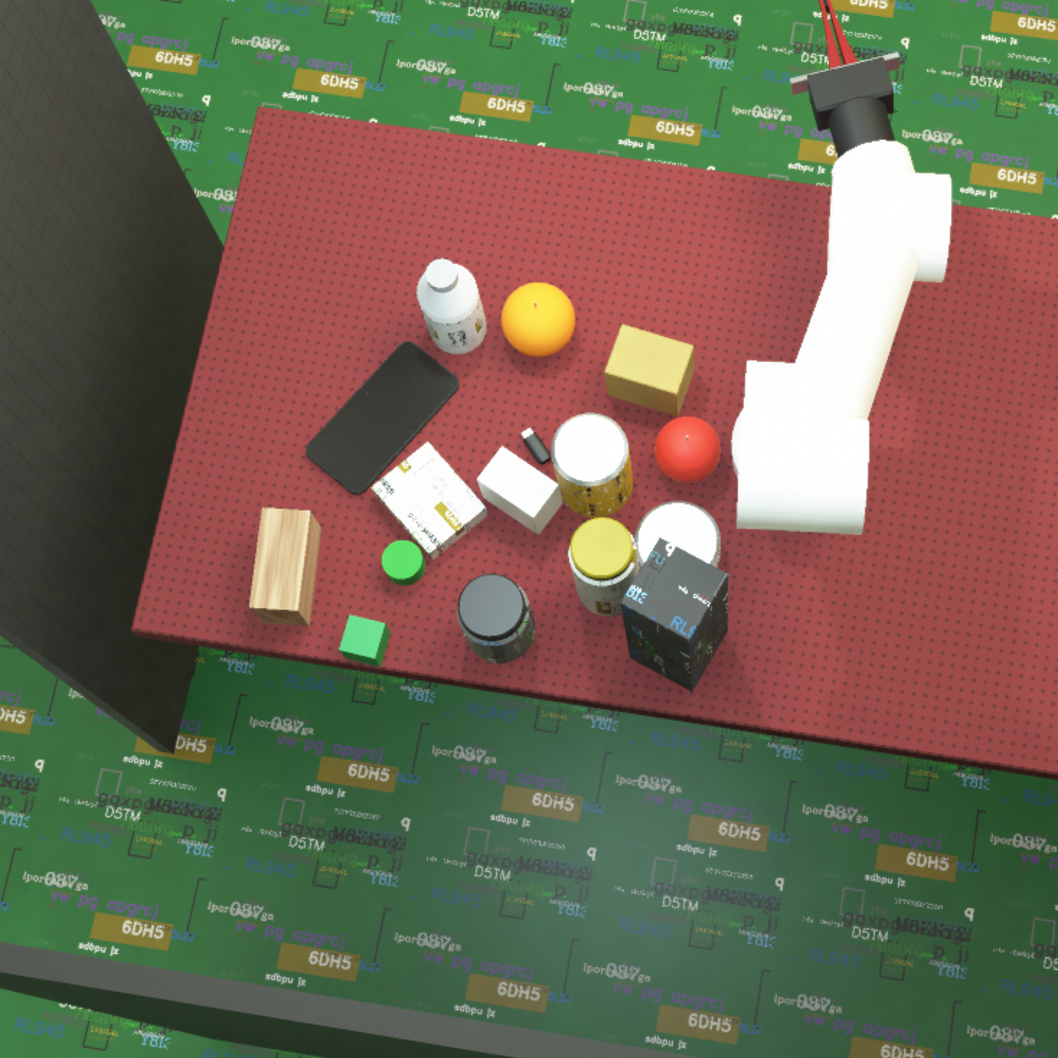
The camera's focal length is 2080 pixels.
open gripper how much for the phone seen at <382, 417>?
0.08 m
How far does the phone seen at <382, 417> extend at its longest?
0.16 m
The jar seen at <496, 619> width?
0.07 m
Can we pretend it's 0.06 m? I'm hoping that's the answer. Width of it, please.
0.07 m
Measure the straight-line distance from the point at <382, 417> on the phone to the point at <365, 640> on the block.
0.24 m
